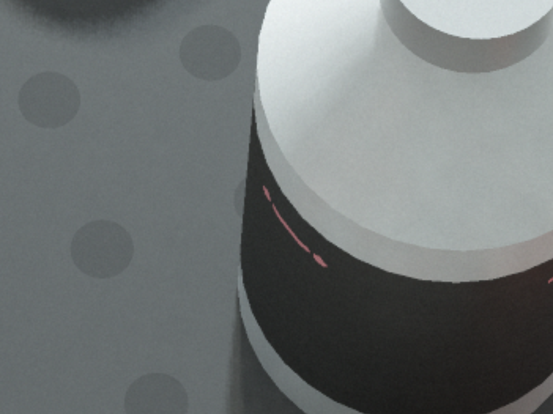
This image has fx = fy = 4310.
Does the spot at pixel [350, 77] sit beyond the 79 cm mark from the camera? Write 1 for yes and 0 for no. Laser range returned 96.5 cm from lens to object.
1
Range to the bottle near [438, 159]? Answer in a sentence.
The camera is 96.2 cm from the bottle near [438, 159].
